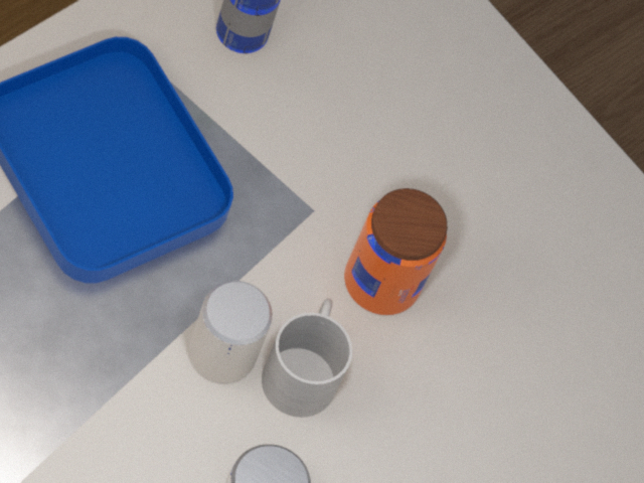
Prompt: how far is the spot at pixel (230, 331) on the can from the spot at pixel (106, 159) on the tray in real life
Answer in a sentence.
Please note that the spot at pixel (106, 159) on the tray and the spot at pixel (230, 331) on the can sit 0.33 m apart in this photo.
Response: No need to estimate: it's 0.33 m.

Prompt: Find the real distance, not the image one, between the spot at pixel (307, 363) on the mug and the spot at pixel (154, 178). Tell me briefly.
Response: Straight line: 0.3 m.

